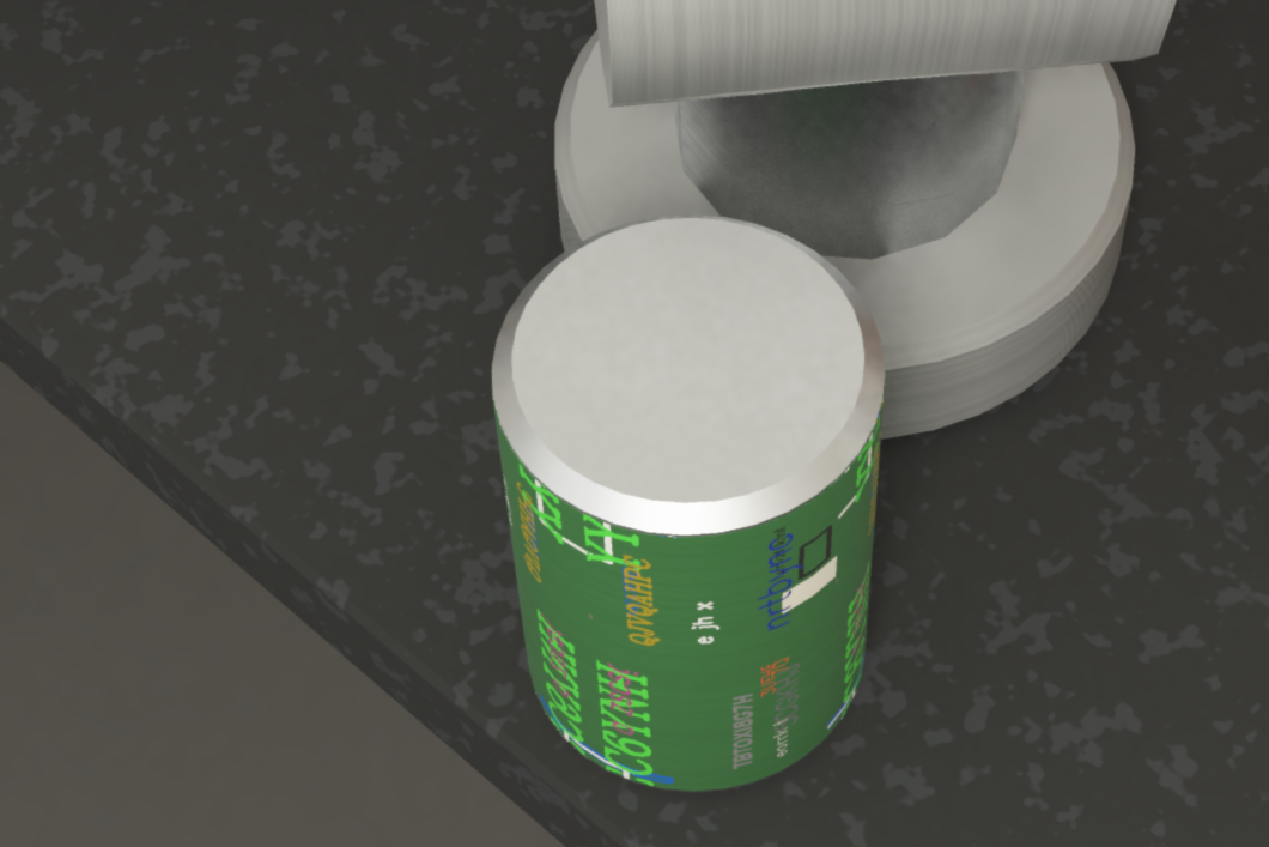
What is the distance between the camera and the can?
495 mm.
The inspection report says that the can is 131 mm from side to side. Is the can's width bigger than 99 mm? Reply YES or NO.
YES.
